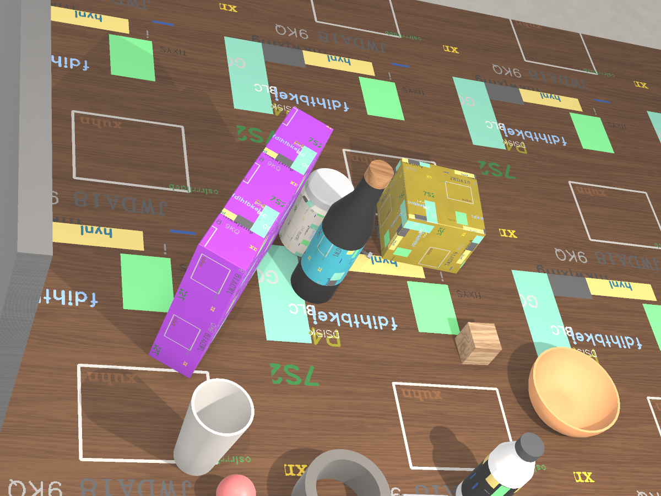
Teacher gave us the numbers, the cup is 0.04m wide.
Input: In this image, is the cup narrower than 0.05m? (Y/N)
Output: Y.
